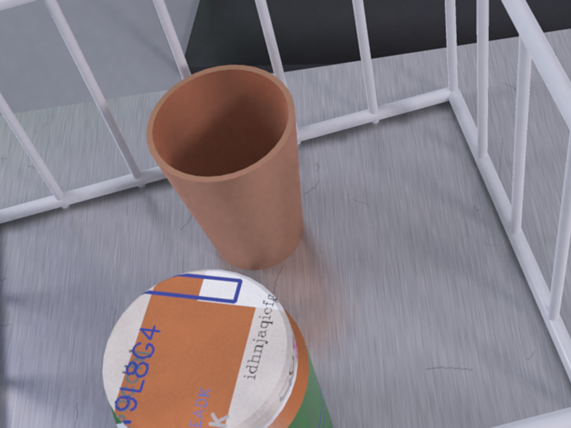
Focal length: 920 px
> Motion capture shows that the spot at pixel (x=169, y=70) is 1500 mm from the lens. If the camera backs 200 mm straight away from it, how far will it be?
1700 mm.
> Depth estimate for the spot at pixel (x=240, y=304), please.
358 mm.
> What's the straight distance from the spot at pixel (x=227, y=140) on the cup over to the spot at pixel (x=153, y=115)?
55 mm.
